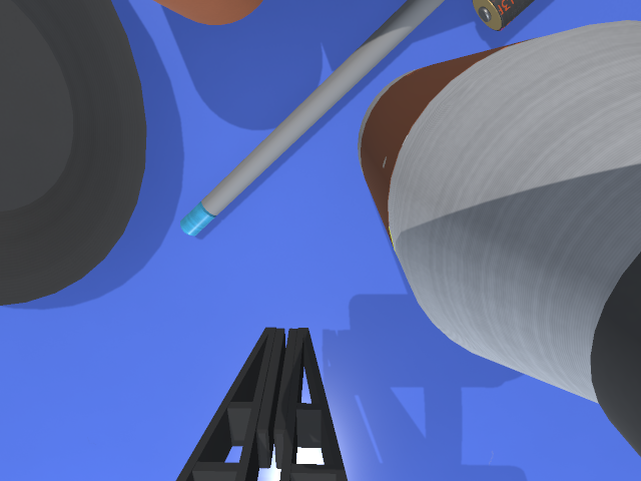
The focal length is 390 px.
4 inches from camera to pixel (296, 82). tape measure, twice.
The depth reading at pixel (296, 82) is 4 inches.
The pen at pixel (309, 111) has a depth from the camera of 4 inches.
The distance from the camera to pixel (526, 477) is 6 inches.
